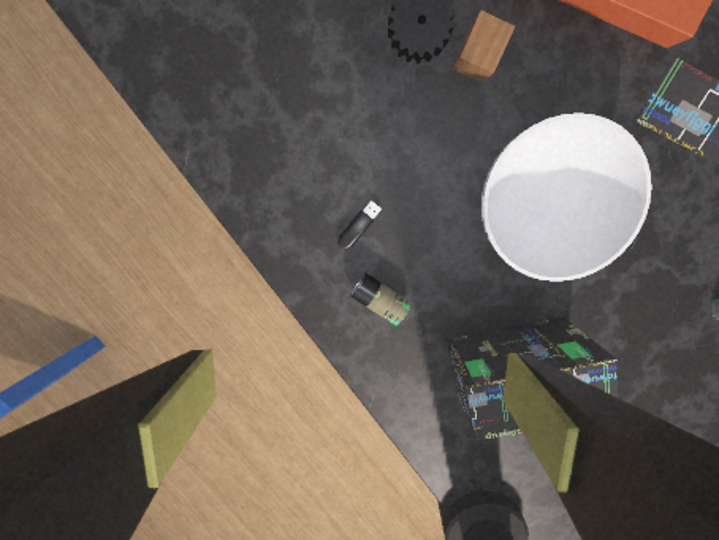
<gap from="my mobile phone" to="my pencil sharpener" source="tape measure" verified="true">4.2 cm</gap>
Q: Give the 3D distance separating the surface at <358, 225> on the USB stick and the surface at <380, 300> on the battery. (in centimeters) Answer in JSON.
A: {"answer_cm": 6.9}
